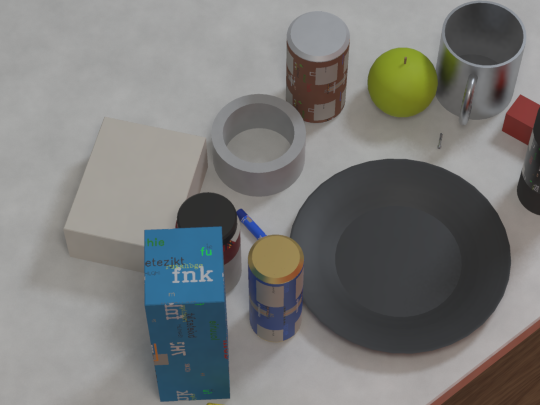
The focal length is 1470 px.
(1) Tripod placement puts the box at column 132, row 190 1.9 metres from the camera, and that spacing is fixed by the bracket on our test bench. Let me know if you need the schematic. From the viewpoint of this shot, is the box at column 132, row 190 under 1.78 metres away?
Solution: No.
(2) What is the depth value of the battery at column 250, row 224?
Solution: 1.95 metres.
